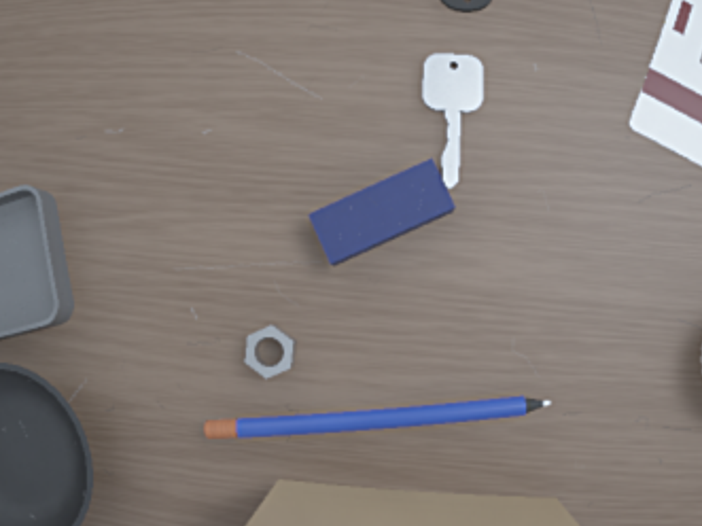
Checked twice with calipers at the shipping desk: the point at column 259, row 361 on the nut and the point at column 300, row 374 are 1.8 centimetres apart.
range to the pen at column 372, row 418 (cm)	27
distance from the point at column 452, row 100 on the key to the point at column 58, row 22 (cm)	19.4
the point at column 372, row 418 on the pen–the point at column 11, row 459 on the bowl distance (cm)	17
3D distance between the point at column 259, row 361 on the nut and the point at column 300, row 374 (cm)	1.8
